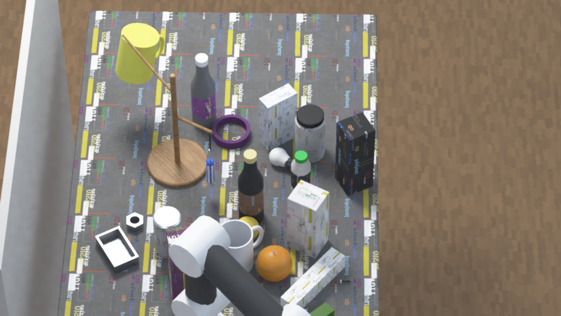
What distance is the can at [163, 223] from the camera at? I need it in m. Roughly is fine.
5.1m

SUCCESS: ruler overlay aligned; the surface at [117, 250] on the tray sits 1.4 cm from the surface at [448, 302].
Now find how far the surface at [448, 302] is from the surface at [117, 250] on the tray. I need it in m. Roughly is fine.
Roughly 1.4m. The 1.4 cm figure must have the wrong number or unit.

